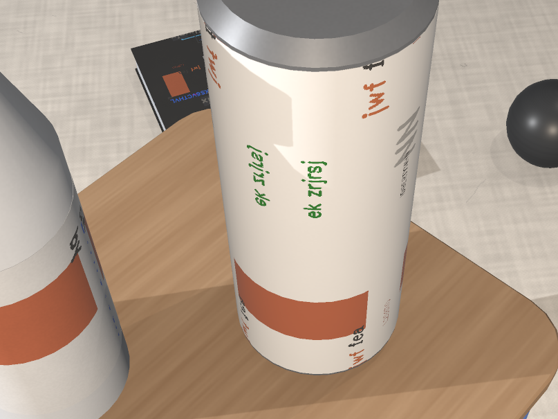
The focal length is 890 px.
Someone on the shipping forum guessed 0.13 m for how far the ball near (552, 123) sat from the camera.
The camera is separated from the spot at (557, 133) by 0.56 m.
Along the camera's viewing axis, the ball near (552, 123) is 0.56 m out.
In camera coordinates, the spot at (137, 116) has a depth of 0.65 m.
